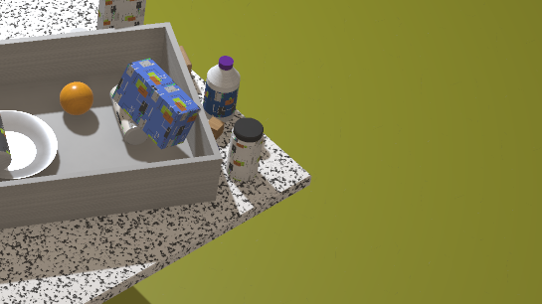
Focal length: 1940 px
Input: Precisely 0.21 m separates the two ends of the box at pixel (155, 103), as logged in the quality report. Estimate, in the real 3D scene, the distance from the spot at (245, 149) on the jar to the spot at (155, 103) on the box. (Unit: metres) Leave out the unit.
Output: 0.23
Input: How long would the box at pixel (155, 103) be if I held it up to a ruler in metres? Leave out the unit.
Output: 0.21
